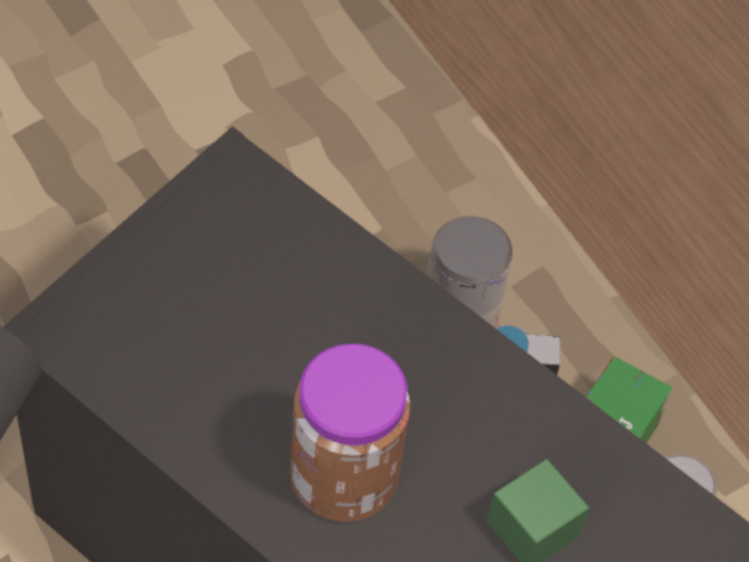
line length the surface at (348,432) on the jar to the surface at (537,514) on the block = 0.15 m.
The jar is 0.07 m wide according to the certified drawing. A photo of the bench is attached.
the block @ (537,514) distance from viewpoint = 1.4 m.
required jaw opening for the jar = 0.07 m.
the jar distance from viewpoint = 1.34 m.
